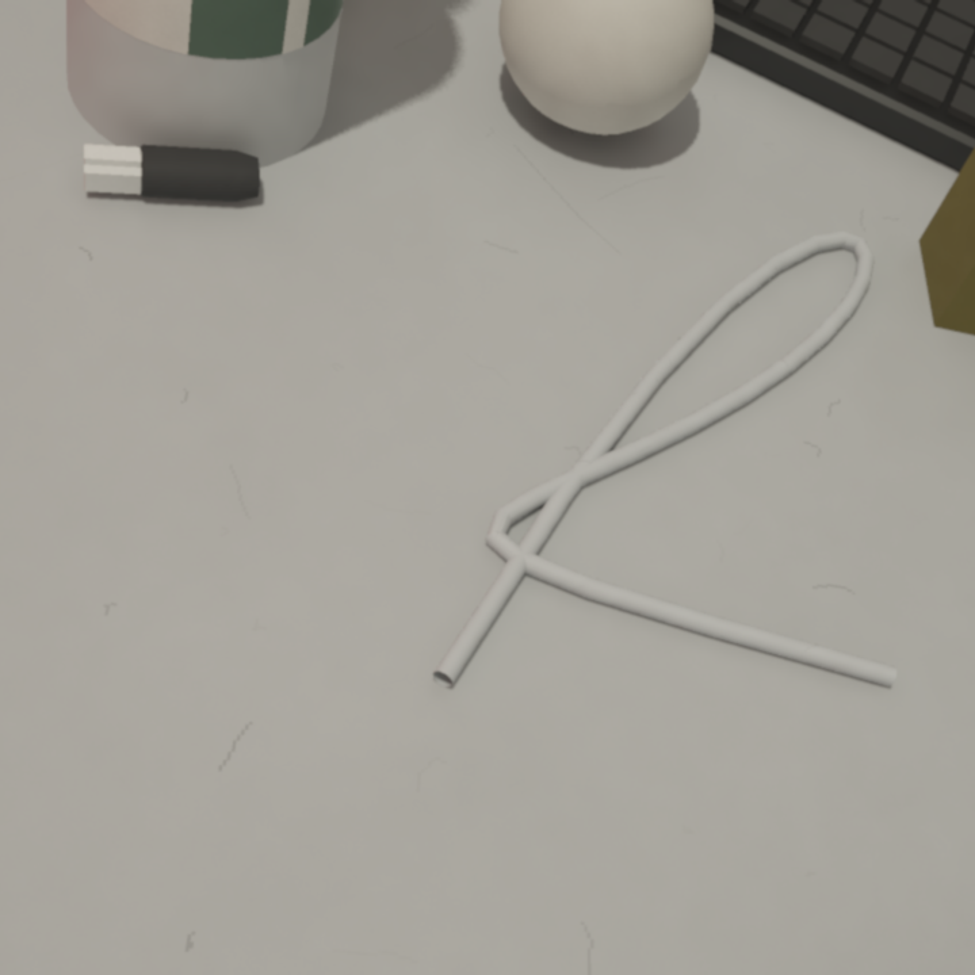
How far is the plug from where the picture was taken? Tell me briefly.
Around 404 mm.

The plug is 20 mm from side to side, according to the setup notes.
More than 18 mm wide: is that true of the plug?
yes

